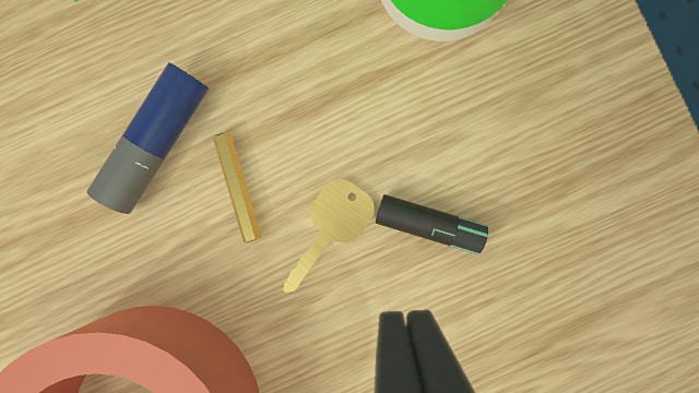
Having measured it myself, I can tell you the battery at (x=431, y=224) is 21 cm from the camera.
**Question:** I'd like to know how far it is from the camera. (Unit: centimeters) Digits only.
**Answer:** 21

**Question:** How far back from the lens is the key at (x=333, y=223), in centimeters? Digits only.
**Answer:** 22.2

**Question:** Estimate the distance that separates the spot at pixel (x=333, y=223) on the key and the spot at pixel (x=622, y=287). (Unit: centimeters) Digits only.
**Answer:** 14

